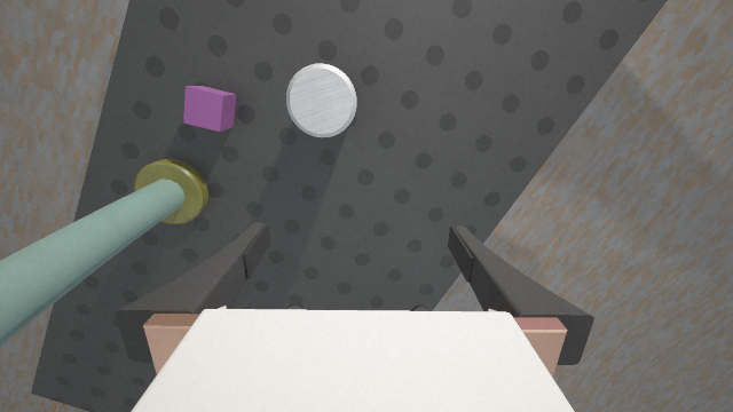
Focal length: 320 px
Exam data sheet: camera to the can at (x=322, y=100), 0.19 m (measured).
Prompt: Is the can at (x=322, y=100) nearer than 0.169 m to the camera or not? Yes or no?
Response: no

